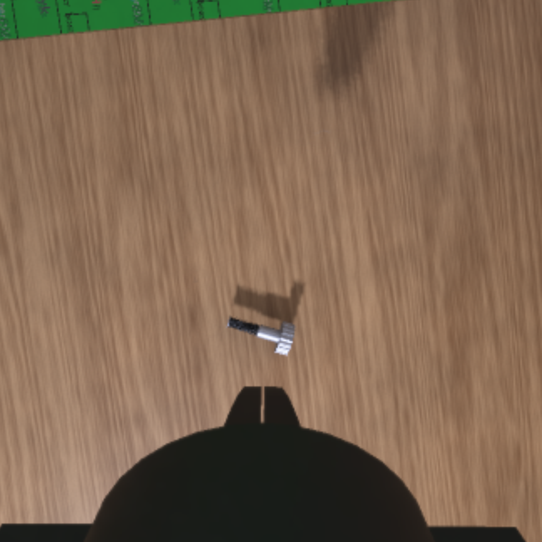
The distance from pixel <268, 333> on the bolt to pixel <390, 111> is 15.7 centimeters.
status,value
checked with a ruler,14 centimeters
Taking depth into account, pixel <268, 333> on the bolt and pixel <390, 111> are 14 centimeters apart.
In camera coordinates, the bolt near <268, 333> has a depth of 21.7 centimeters.
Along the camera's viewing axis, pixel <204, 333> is 22.7 centimeters out.
